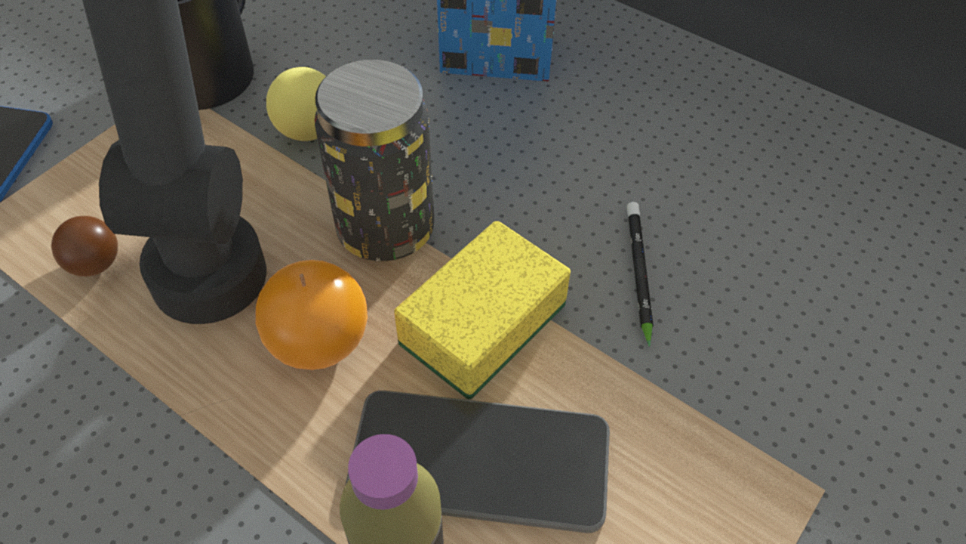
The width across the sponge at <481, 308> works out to 0.07 m.
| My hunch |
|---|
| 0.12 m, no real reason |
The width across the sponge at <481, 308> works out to 0.07 m.
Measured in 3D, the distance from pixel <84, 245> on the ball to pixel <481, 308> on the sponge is 0.27 m.
